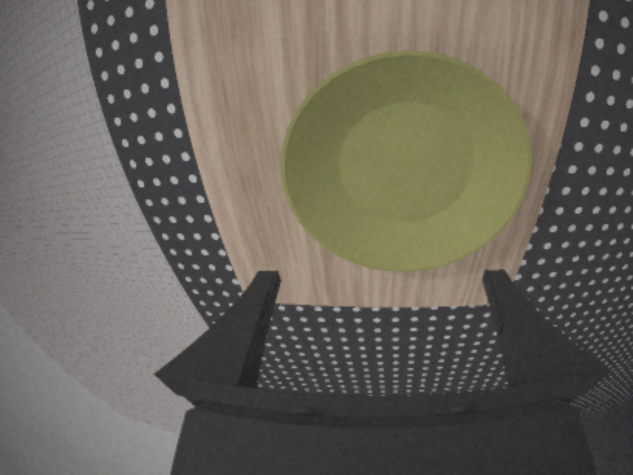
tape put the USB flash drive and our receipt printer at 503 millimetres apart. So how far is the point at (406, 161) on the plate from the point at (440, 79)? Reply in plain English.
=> ~68 millimetres
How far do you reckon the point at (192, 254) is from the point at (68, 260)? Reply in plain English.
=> About 1814 millimetres, straight-line.
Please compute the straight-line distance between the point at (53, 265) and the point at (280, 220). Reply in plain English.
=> Estimated: 2173 millimetres.
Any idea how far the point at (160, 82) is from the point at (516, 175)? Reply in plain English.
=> Around 278 millimetres.
